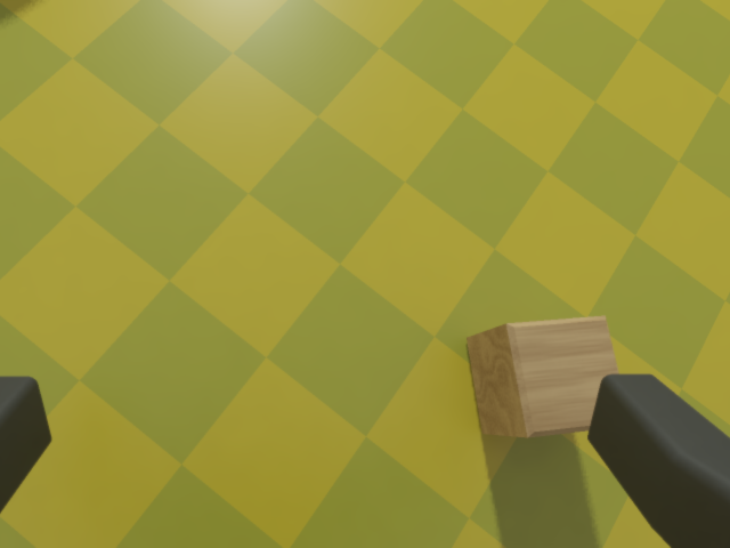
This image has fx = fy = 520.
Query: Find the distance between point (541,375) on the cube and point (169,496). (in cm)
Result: 8.4cm.
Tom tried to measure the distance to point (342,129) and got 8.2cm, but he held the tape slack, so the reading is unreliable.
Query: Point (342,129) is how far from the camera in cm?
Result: 14.3cm.
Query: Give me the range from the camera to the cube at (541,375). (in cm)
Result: 11.1cm.
